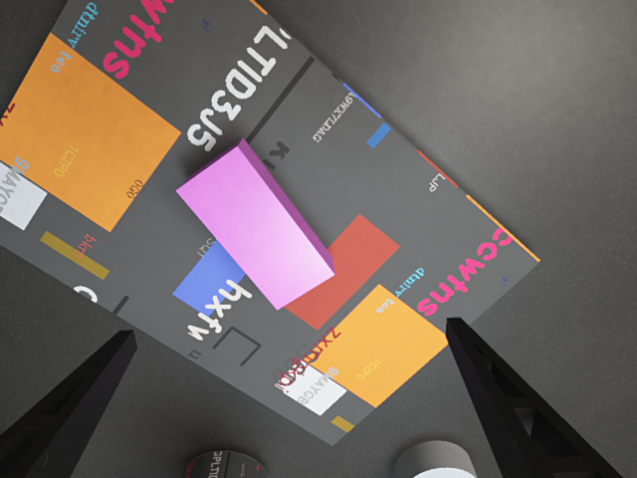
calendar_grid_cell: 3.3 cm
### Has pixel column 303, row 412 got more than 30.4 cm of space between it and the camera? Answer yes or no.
No.

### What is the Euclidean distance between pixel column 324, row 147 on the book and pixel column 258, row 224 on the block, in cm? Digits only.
4.3

